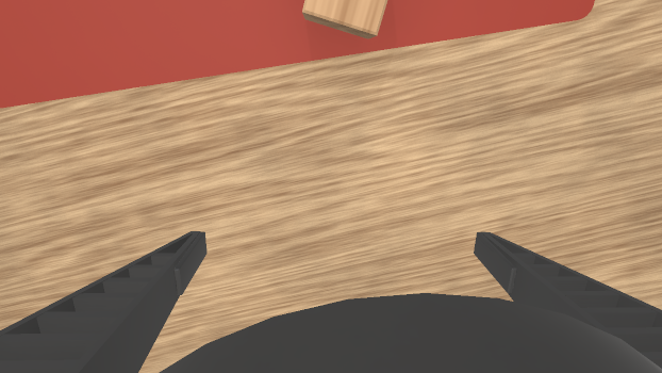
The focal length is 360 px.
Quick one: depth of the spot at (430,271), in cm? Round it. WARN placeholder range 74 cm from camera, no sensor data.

26 cm

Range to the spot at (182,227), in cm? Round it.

24 cm

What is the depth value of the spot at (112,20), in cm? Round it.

20 cm

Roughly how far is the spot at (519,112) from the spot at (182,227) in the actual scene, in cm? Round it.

23 cm

